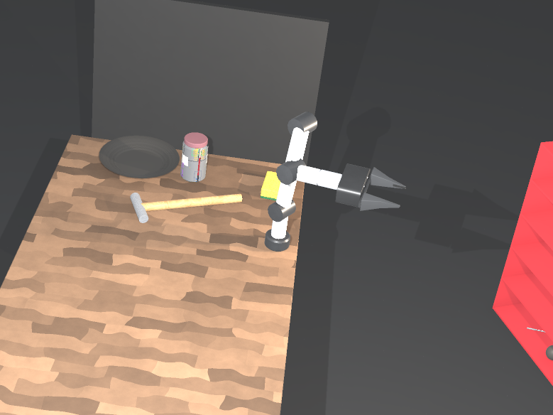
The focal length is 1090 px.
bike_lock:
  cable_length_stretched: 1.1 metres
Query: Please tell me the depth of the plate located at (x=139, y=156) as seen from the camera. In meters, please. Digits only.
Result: 3.3
